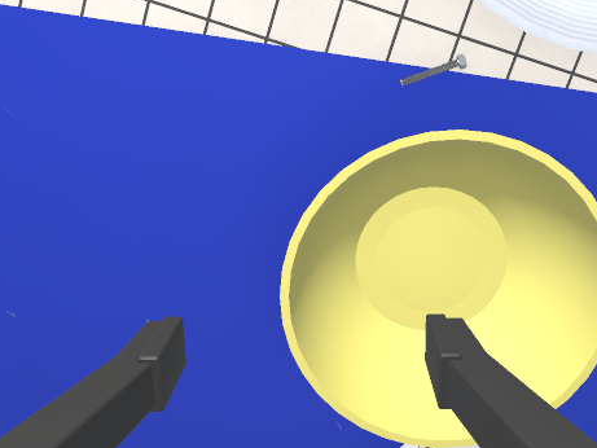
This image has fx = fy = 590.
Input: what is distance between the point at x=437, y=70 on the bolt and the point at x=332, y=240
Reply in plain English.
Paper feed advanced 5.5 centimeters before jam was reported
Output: A string stretched from the point at x=437, y=70 on the bolt to the point at x=332, y=240 would measure 7.4 centimeters.
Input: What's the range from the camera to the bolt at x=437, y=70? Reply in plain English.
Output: The bolt at x=437, y=70 has a depth from the camera of 21.1 centimeters.
